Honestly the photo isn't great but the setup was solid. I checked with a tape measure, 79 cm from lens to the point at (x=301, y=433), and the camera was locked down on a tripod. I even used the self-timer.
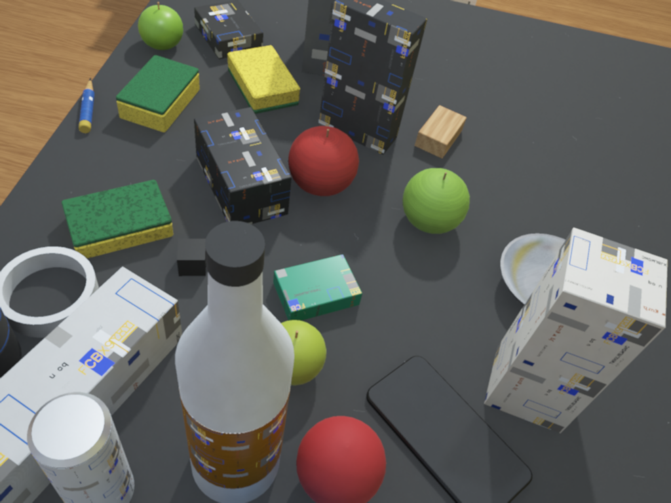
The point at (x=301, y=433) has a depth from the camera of 79 cm.
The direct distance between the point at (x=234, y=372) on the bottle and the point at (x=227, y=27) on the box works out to 90.4 cm.
